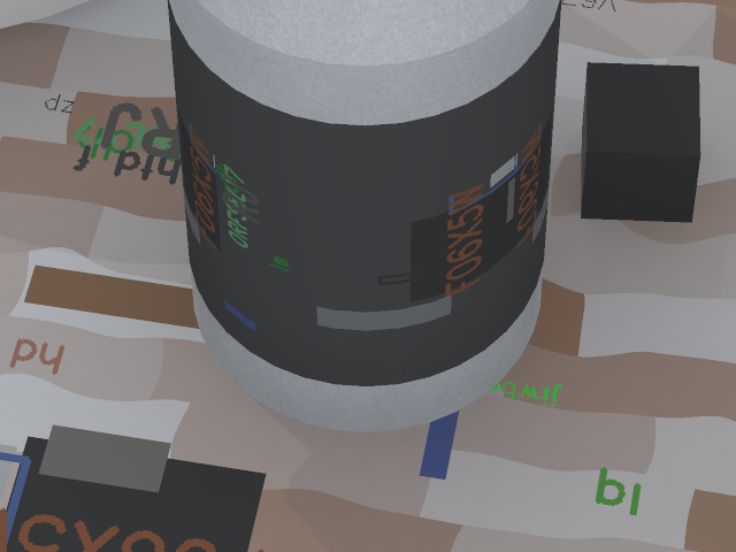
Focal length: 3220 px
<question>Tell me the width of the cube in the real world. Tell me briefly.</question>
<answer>In reality, the cube is 21 millimeters wide.</answer>
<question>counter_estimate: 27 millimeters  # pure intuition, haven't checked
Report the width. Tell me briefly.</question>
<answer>The cube has a width of 21 millimeters.</answer>
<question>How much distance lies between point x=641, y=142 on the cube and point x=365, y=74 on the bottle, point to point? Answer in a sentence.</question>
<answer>A straight line from point x=641, y=142 on the cube to point x=365, y=74 on the bottle would be 107 millimeters long.</answer>
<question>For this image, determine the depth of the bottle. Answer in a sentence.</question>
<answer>In camera coordinates, the bottle has a depth of 490 millimeters.</answer>
